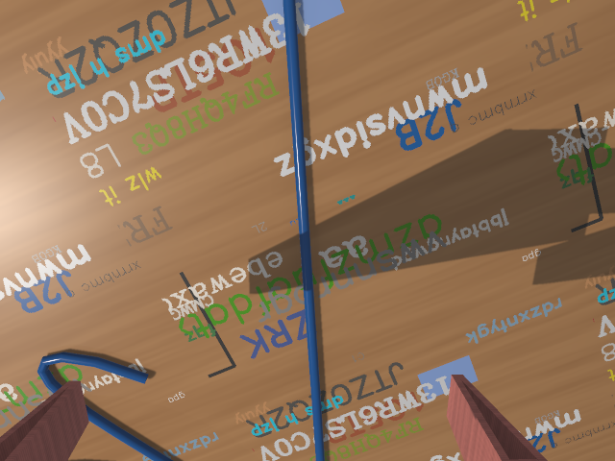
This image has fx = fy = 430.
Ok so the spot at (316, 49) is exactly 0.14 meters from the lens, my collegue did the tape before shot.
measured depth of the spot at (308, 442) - 0.188 meters
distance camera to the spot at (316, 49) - 0.14 meters
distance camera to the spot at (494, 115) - 0.149 meters
